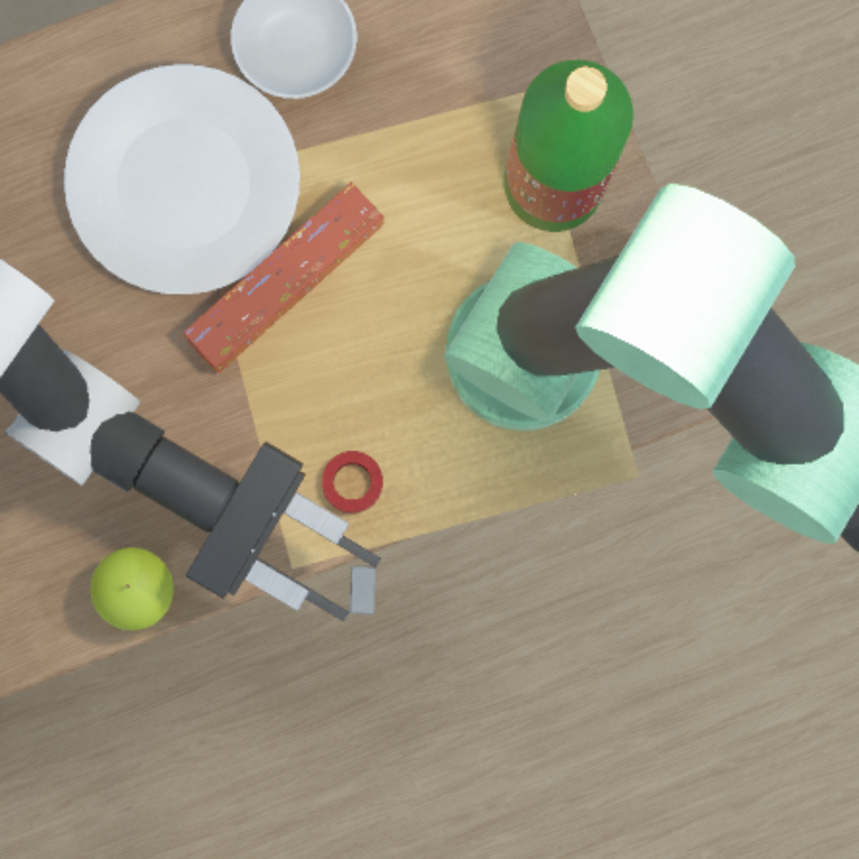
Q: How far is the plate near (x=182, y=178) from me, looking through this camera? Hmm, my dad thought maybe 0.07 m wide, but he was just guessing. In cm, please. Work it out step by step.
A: True span ≈ 20.2 cm
Endpoints: (77, 231), (285, 127)
Span in pixels = √((285 - 77)² + (231 - 127)²) = 233 px
Focal length ≈ 2410 px
Depth = focal length · true span / span in pixels = 2410 · 20.2 / 233 = 208.9 cm
